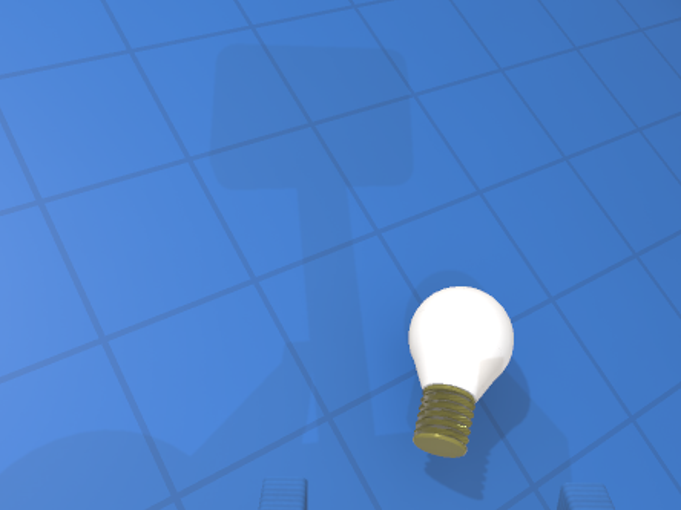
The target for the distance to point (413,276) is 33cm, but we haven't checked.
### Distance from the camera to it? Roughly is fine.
~25cm

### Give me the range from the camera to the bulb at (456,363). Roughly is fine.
~21cm

